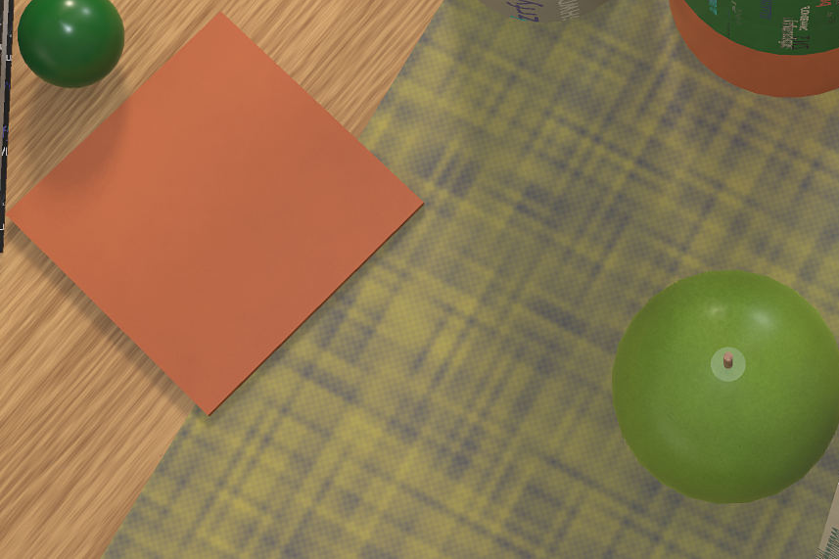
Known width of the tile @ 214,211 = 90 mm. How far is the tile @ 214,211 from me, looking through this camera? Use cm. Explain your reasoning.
Actual span ~ 9.0 cm (from the question)
Edge pixels: (108, 315), (319, 104)
Apparent span = sqrt((319 - 108)**2 + (315 - 104)**2) = 298 px
Focal length ~ 2360 px
Depth = focal length * actual span / apparent span = 2360 * 9.0 / 298 = 71.3 cm
